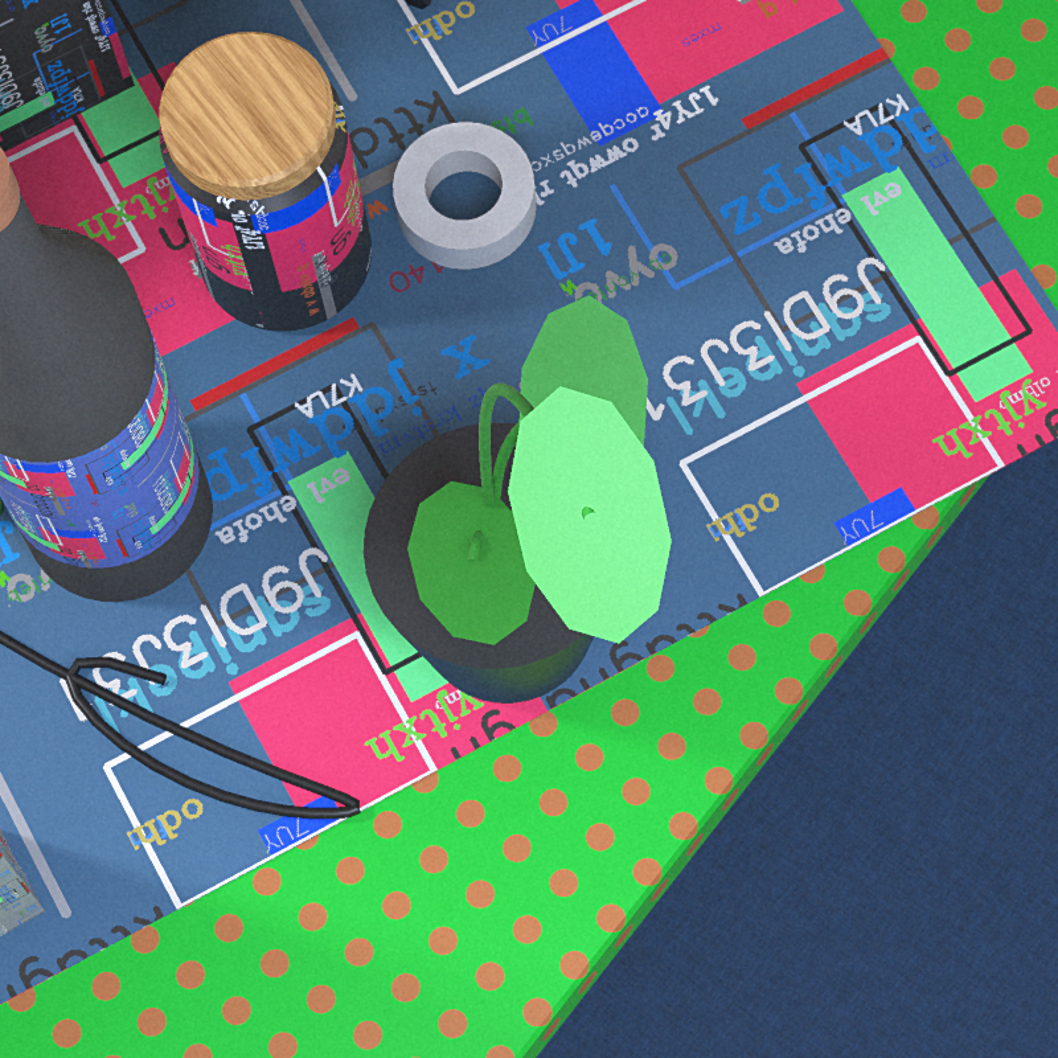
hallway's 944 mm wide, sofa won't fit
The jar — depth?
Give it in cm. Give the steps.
Physical span ≈ 7.0 cm
Edges: (180, 210), (352, 152)
Span in the image = sqrt((352 - 180)^2 + (210 - 152)^2) = 182 px
Focal length ≈ 3330 px
Distance from the camera = focal length * physical span / span in the image = 3330 * 7.0 / 182 = 128.1 cm
